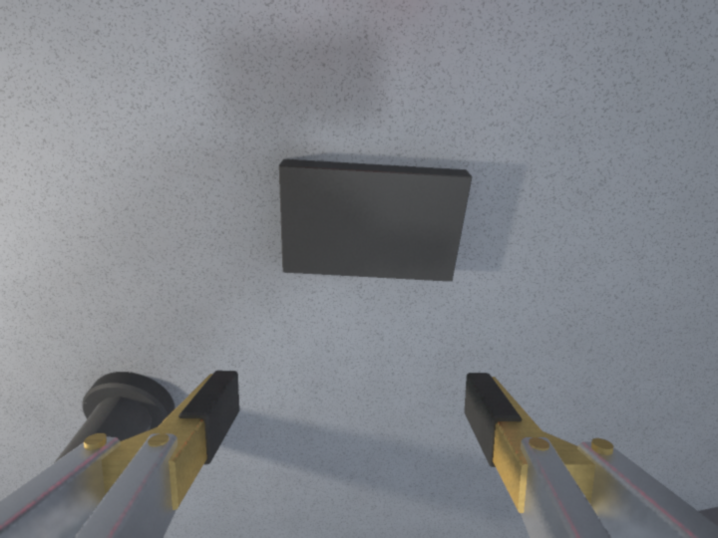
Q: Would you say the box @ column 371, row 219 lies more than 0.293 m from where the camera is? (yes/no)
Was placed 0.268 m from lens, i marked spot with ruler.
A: no
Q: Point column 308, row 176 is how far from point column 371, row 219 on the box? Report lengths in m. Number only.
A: 0.049
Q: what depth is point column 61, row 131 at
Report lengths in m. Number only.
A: 0.261
